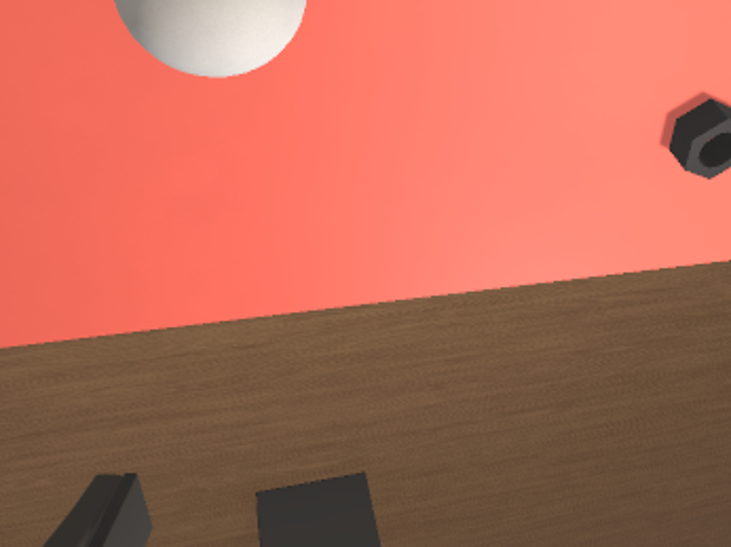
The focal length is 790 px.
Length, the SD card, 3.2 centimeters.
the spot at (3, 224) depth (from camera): 33.2 centimeters
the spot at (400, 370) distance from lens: 207.5 centimeters
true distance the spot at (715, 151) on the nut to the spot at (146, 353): 161.6 centimeters
